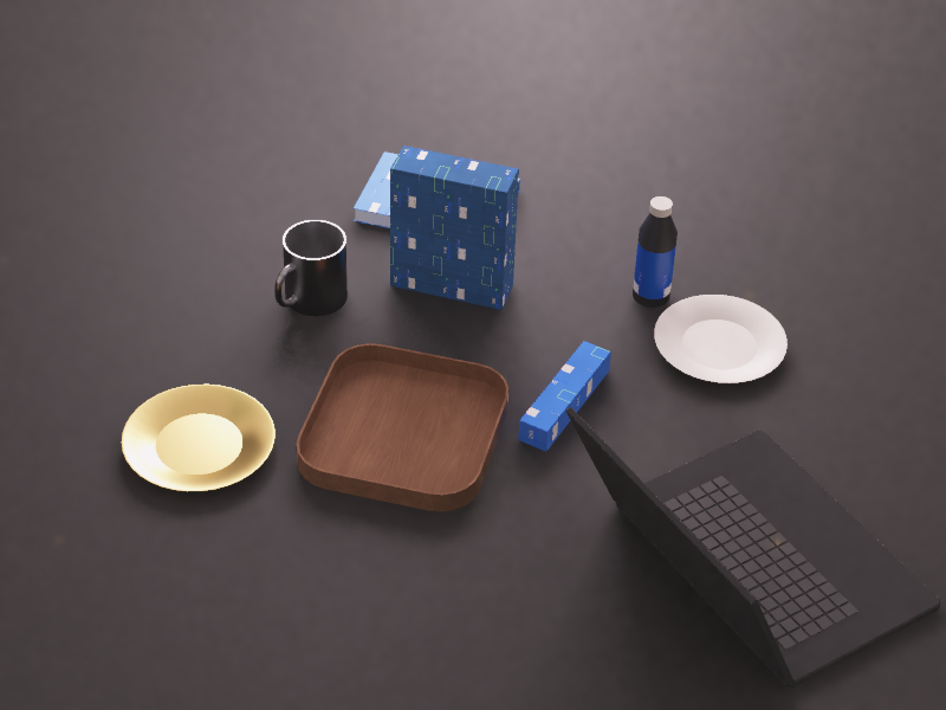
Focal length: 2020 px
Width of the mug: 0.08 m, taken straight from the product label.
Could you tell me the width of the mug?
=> 0.08 m
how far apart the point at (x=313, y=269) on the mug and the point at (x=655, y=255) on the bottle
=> 0.44 m
